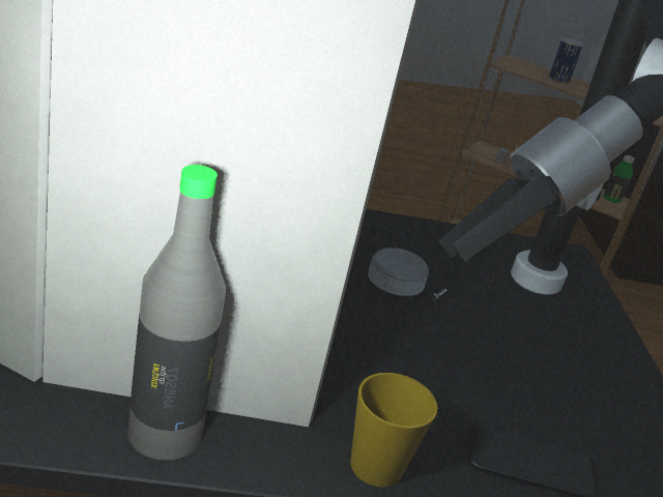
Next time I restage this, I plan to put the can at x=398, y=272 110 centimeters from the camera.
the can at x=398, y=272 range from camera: 113.1 centimeters.
